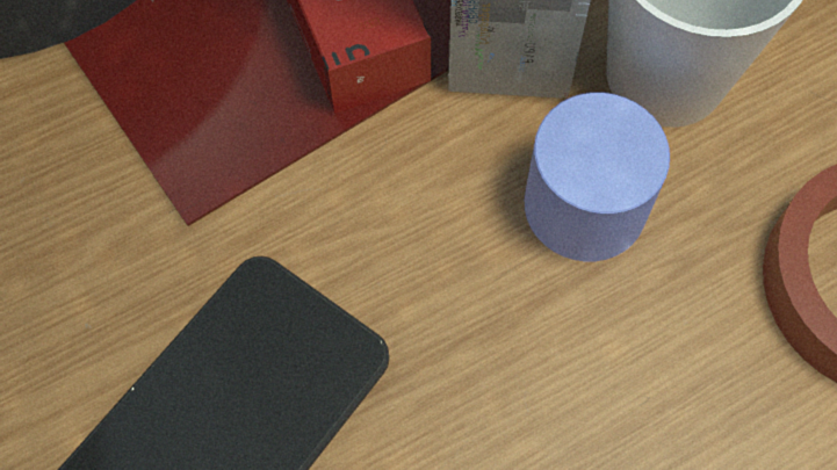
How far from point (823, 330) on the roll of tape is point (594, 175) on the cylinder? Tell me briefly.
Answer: Straight line: 112 millimetres.
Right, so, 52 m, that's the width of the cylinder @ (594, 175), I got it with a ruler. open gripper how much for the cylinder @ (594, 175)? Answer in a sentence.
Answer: I think there's been a mix-up: it looks like 52 millimetres, not 52 m.
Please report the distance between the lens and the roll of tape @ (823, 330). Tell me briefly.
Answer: Maybe 443 millimetres.
